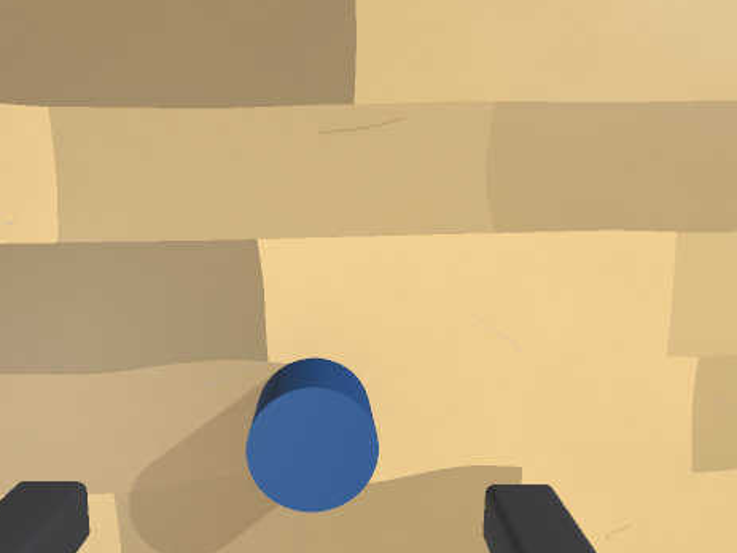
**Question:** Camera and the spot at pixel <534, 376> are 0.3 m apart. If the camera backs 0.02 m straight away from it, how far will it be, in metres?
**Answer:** 0.32 m

